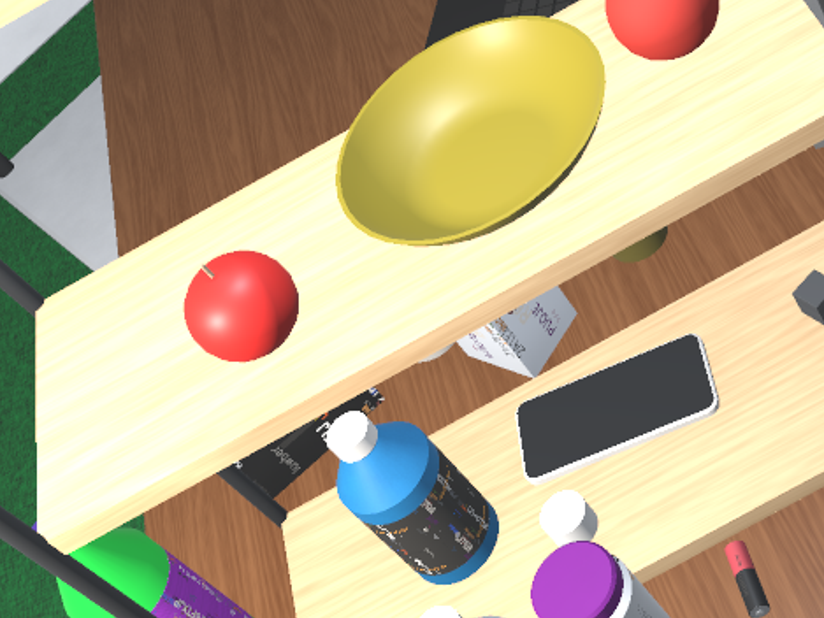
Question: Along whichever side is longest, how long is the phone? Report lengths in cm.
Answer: 14.9 cm

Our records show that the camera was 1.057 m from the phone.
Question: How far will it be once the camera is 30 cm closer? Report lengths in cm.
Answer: 75.7 cm

